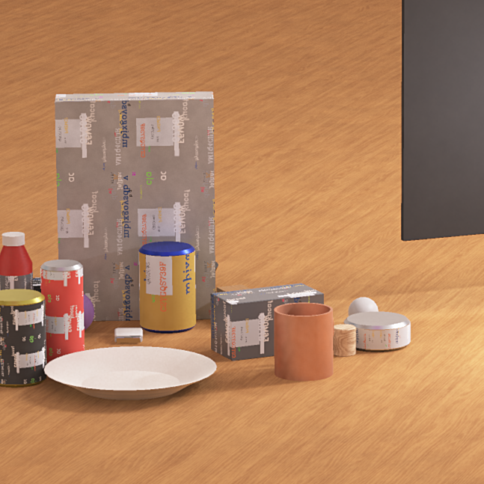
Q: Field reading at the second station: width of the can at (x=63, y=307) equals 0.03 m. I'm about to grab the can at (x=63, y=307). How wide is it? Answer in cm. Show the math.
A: Actual span ≈ 3.0 cm (from the question)
No estimate is needed, so the answer is 3.0 cm.
